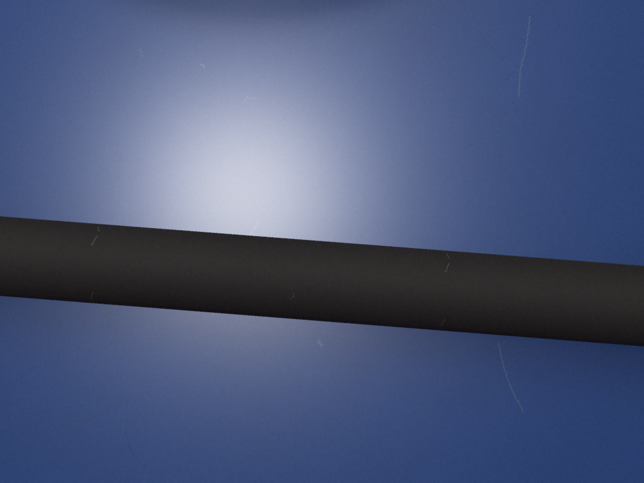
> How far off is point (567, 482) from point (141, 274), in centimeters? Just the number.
14.9
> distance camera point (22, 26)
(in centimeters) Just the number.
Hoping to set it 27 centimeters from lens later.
44.5
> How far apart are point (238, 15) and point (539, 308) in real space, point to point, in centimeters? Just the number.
13.7
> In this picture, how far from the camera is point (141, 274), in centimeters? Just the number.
41.1
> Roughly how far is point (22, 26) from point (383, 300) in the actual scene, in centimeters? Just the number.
15.1
